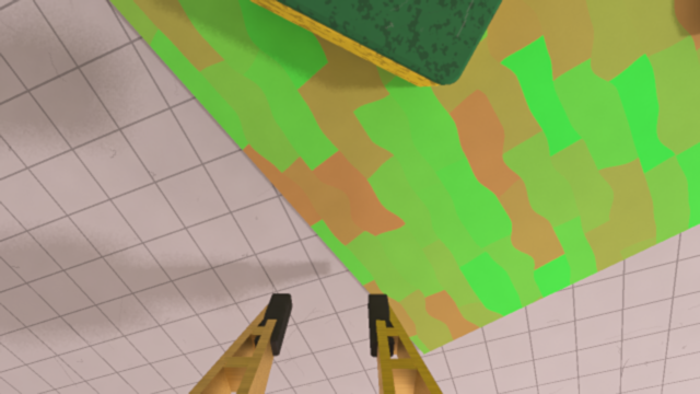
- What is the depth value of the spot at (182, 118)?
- 99 mm
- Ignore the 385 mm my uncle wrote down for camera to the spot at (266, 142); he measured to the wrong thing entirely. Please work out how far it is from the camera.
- 99 mm
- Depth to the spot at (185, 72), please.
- 90 mm
